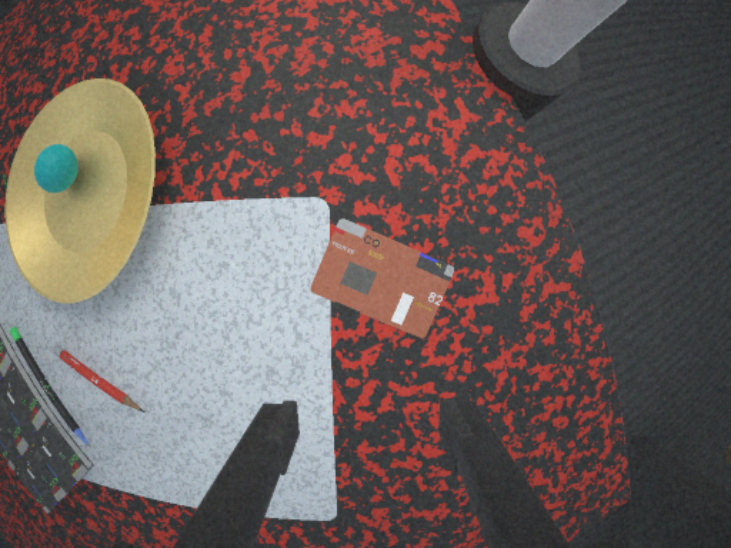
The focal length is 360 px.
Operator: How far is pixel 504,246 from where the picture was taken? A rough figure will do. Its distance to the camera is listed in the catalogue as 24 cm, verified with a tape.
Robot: You said it's 24 cm.
